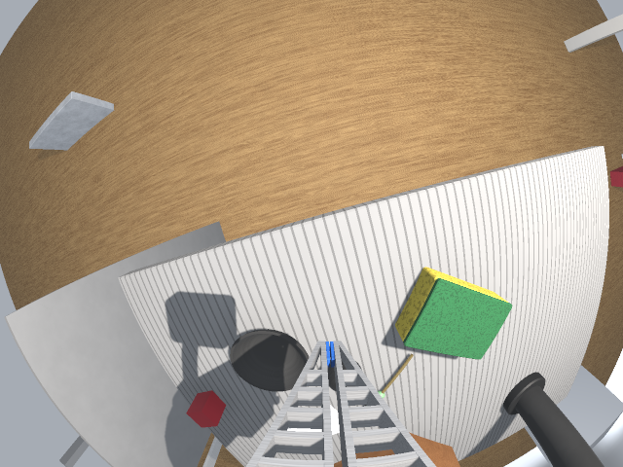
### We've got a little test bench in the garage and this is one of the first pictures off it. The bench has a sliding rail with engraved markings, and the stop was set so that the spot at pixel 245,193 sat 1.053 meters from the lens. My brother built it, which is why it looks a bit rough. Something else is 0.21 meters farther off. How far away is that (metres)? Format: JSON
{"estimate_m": 1.263}

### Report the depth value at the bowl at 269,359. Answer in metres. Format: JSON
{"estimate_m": 0.225}

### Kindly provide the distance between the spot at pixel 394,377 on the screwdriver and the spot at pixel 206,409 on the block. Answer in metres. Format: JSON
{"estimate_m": 0.213}

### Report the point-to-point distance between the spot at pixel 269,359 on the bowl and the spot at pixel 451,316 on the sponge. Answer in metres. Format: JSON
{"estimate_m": 0.176}

